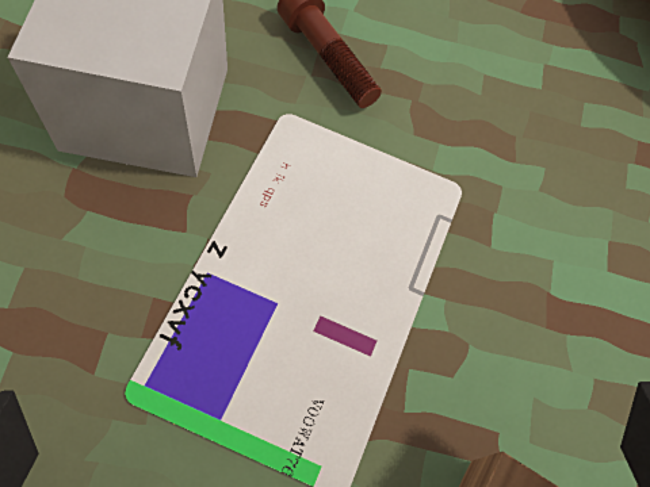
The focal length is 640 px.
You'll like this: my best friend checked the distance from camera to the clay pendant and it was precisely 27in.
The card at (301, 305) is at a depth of 6.1in.
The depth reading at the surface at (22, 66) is 5.3in.
